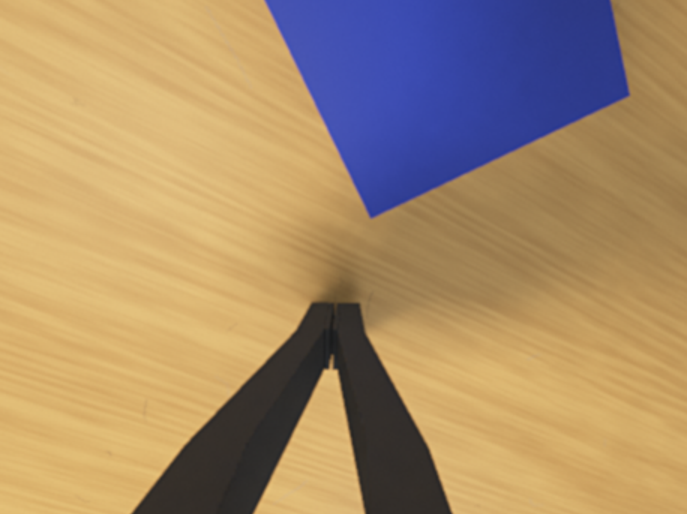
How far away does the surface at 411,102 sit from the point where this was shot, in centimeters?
The camera is 13.3 centimetres from the surface at 411,102.

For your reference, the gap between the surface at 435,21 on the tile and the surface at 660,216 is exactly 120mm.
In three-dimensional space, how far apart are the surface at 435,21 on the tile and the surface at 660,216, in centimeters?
12 centimetres, going by the figure you gave.

